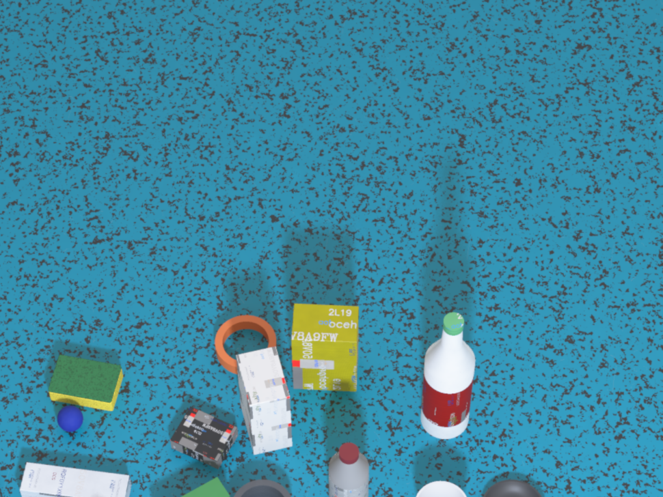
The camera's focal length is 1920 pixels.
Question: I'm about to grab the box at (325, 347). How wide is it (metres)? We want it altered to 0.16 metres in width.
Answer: 0.1

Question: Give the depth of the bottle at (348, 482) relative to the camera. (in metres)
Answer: 2.88

